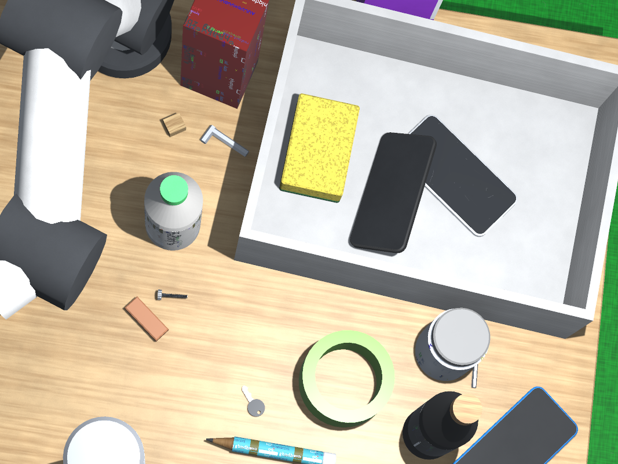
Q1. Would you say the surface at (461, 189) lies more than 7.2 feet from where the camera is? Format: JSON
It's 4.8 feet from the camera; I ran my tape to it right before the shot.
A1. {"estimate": false}

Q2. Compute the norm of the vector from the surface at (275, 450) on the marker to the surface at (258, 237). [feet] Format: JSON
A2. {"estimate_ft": 0.6}

